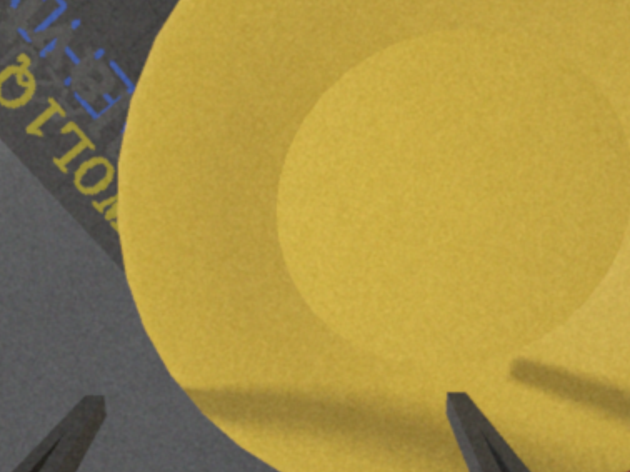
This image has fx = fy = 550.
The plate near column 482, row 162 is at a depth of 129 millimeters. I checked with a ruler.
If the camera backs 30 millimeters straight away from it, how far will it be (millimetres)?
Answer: 159
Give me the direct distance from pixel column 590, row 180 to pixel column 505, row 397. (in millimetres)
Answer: 59
